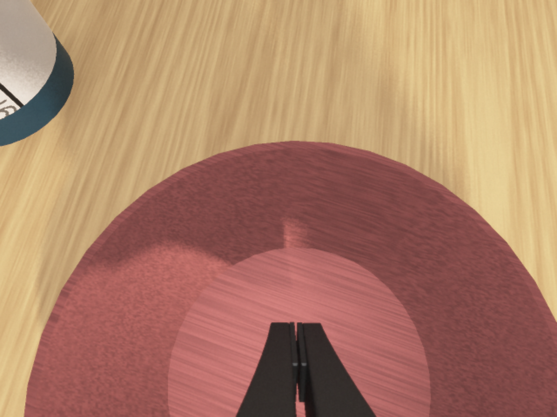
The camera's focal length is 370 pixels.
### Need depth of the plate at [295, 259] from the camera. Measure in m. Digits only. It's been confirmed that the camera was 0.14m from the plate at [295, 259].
0.14

